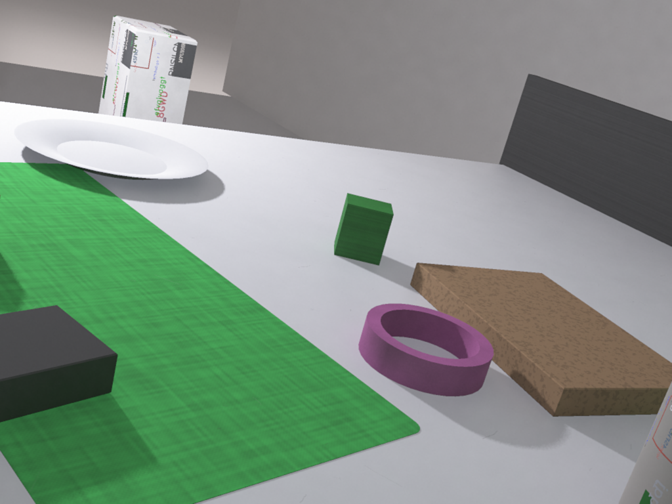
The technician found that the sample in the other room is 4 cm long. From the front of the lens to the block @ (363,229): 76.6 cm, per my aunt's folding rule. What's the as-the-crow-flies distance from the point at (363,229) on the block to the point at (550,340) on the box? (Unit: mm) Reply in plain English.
215 millimetres
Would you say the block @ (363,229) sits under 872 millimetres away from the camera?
Yes.
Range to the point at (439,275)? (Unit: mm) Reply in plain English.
The camera is 719 millimetres from the point at (439,275).
